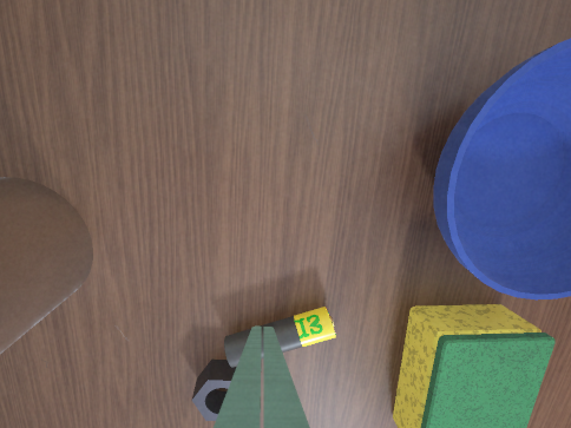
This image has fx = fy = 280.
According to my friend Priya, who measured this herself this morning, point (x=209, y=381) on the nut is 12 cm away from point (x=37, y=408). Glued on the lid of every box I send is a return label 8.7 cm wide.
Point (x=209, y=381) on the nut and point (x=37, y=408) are 12 cm apart.
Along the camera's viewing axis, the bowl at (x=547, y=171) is 16 cm out.
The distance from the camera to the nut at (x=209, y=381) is 15 cm.
